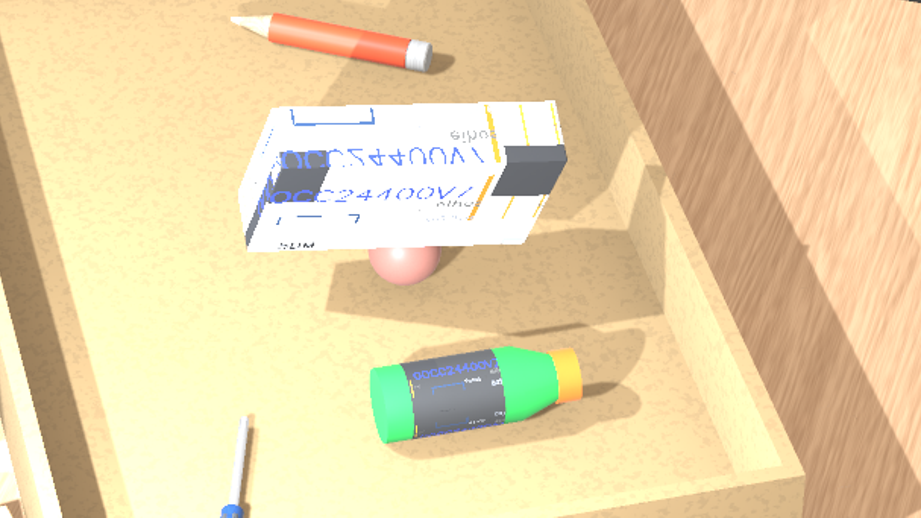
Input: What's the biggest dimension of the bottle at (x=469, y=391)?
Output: The true length of the bottle at (x=469, y=391), not its pixel size, is 12 centimeters.
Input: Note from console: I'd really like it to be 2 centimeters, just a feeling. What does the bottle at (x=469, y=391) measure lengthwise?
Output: The longest visible dimension of the bottle at (x=469, y=391) is 12 centimeters.
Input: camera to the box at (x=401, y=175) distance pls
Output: Along the camera's viewing axis, the box at (x=401, y=175) is 233 centimeters out.
